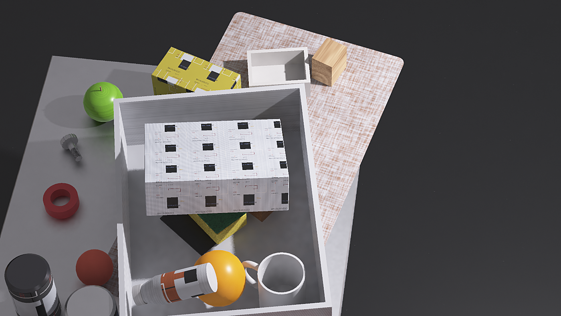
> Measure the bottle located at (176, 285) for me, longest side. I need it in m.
0.12 m or so.
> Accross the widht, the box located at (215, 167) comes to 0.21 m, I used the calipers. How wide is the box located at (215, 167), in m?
The answer is 0.21 m.
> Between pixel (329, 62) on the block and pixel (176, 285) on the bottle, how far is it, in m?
It comes to 0.53 m.
